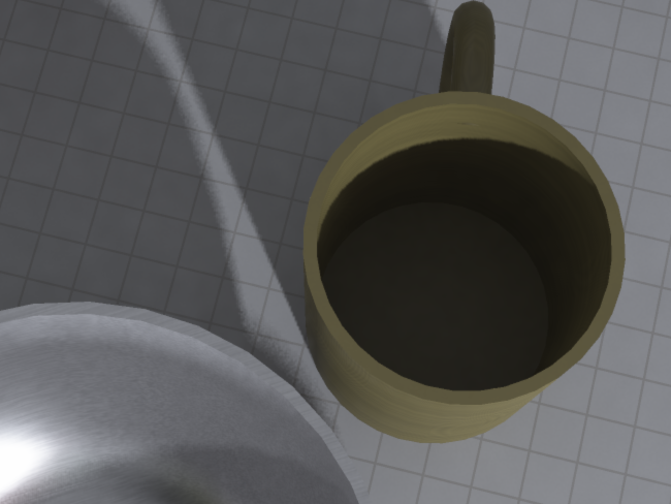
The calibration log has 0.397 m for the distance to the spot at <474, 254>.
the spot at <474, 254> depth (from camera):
0.397 m.
